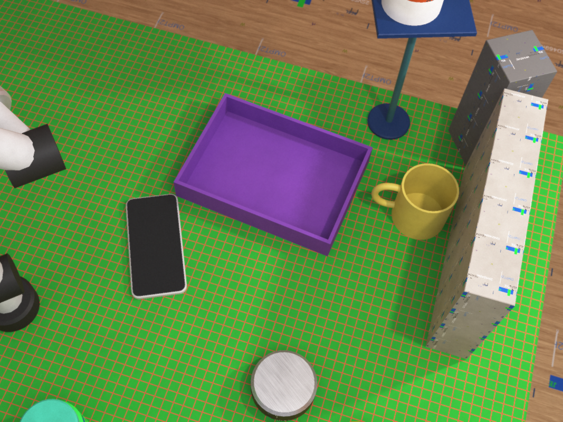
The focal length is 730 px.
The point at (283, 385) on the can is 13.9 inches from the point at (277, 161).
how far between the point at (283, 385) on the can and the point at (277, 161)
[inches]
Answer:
13.9 inches
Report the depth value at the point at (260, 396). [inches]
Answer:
approximately 35.8 inches
